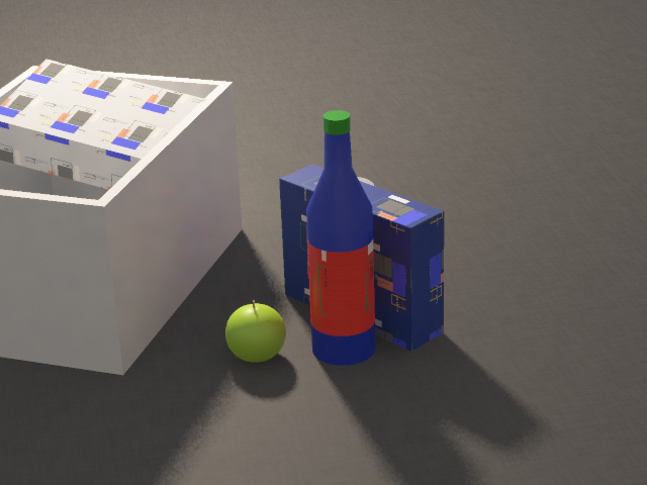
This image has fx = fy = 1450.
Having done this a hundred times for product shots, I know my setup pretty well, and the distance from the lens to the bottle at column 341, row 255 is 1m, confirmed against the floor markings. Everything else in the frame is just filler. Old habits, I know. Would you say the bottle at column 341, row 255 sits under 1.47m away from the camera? Yes.
